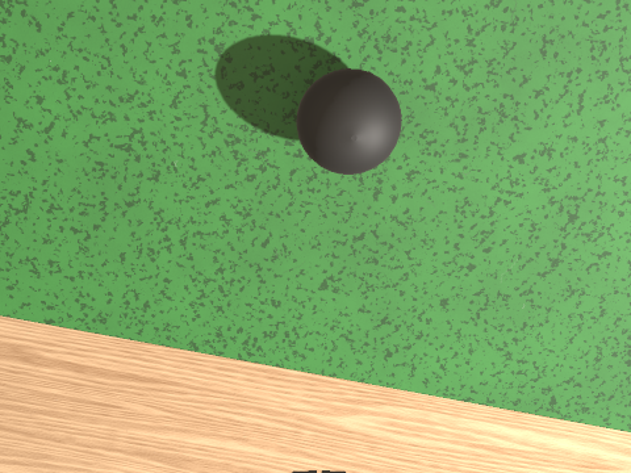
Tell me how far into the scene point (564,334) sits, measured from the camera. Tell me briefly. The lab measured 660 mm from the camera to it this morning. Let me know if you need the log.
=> Depth: 660 mm.
